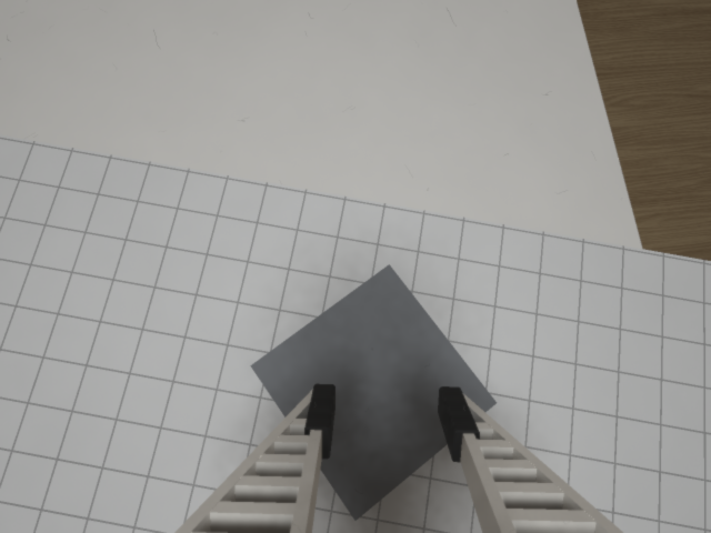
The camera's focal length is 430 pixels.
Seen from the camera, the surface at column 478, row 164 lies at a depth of 281 millimetres.
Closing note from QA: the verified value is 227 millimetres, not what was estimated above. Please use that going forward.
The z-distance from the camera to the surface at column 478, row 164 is 227 millimetres.
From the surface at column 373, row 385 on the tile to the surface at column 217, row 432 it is 74 millimetres.
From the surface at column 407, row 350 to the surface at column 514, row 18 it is 202 millimetres.
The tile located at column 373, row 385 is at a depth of 198 millimetres.
